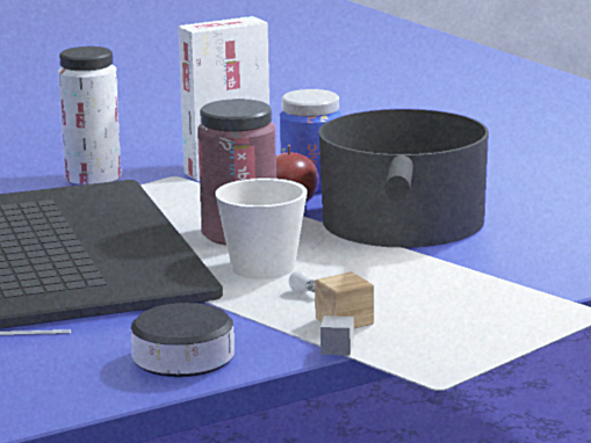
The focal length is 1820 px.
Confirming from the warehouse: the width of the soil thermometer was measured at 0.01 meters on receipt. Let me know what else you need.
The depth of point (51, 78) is 2.43 meters.
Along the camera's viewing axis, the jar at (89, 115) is 1.94 meters out.
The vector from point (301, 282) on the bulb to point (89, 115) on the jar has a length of 0.41 meters.
